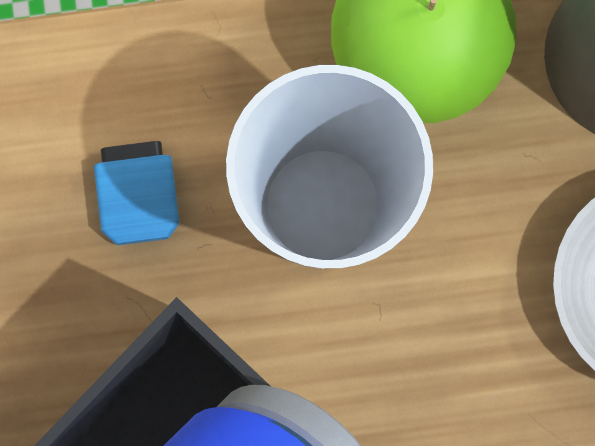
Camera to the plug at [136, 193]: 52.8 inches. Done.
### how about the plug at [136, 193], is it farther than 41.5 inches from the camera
Yes

